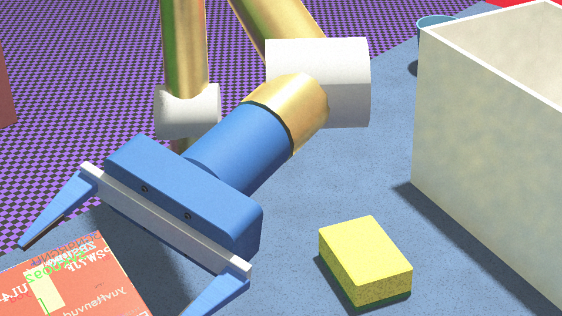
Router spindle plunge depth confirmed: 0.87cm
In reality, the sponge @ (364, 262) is 7.5cm wide.
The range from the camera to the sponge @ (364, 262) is 85.7cm.
